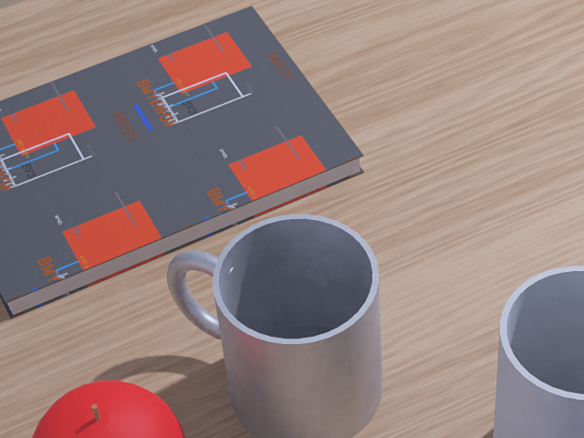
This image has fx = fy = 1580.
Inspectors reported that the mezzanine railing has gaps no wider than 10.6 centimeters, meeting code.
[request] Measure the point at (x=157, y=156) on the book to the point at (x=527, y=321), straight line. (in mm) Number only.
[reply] 270
